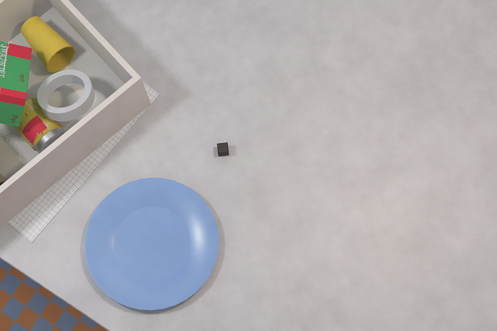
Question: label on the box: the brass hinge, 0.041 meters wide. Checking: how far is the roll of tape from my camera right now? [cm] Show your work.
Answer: Real span ≈ 9.9 cm
Edges: (41, 108), (91, 83)
Span in pixels = √((91 − 41)² + (108 − 83)²) = 56 px
Focal length ≈ 820 px
Depth = focal length × real span ÷ span in pixels = 820 × 9.9 ÷ 56 = 145.0 cm
